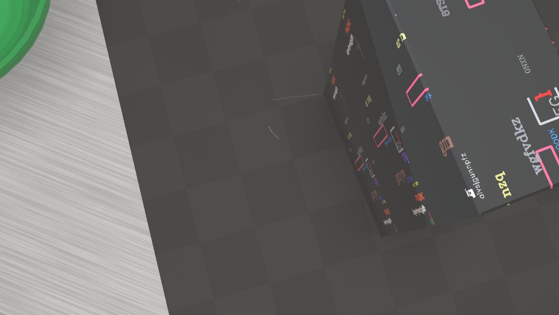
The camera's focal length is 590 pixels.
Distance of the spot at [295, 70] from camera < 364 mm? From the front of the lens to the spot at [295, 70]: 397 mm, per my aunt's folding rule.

No

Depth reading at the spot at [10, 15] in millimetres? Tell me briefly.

The distance between the lens and the spot at [10, 15] is 400 mm.

